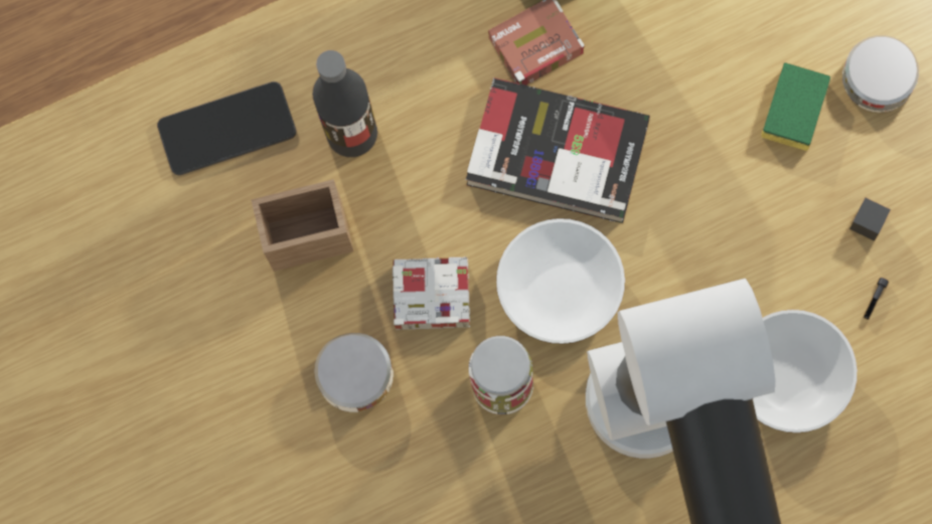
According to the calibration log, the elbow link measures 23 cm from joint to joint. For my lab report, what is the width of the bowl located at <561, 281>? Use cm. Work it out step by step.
Depth ≈ 230.0 cm
Endpoints: (497, 281), (623, 281)
Size in pixels = 623 - 497 = 126 px
Focal length ≈ 2040 px
True size = depth * size in pixels / focal length = 230.0 * 126 / 2040 = 14.2 cm
